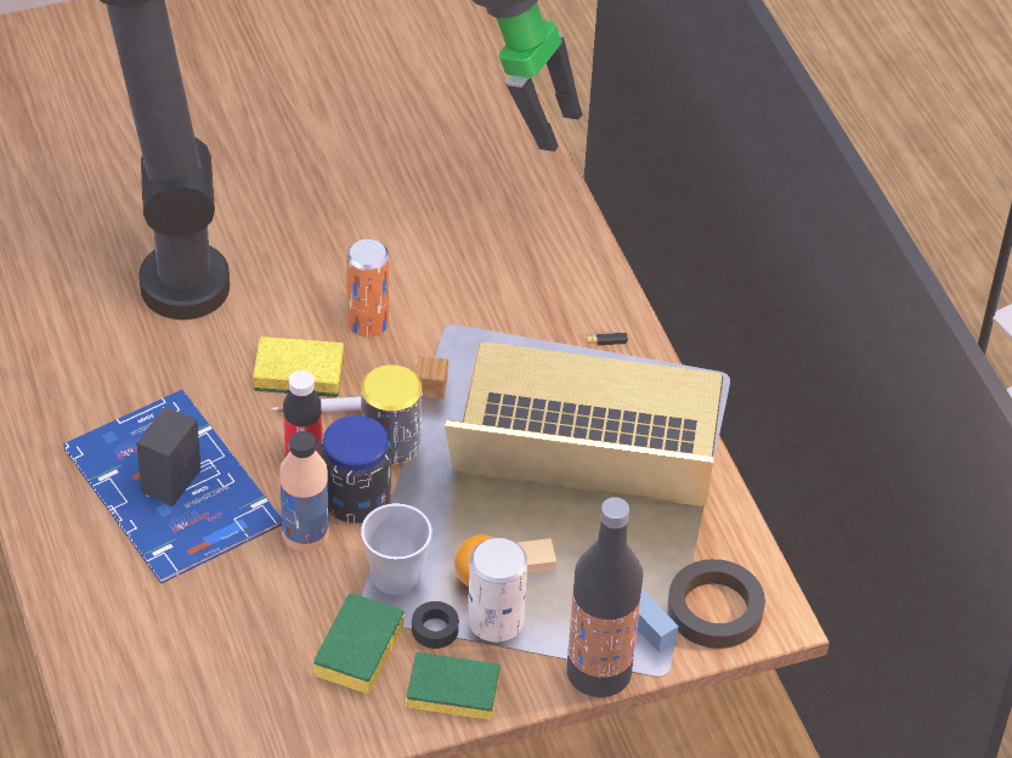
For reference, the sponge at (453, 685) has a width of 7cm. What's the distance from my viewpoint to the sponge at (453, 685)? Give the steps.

Actual size ≈ 7.0 cm (from the question)
Opposite edges: (449, 713), (457, 657)
Size in the image = √((457 − 449)² + (713 − 657)²) = 57 px
Focal length ≈ 2790 px
Distance from the camera = focal length × actual size ÷ size in the image = 2790 × 7.0 ÷ 57 = 342.6 cm
